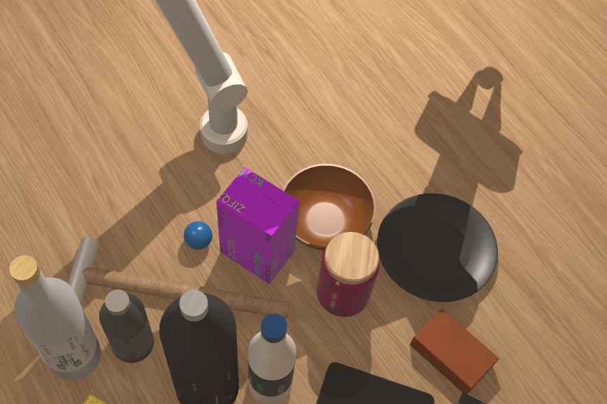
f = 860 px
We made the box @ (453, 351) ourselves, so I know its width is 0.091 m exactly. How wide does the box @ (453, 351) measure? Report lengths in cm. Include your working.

Real size ≈ 9.1 cm (your figure)
So the width is 9.1 cm.
